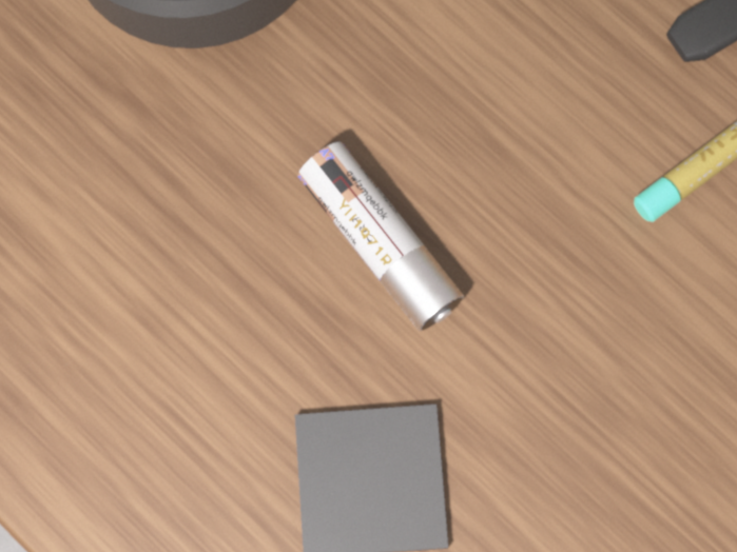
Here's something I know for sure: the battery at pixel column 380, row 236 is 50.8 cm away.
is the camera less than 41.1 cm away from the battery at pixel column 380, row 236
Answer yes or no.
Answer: no
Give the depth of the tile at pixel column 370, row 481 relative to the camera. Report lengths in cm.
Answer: approx. 50.3 cm
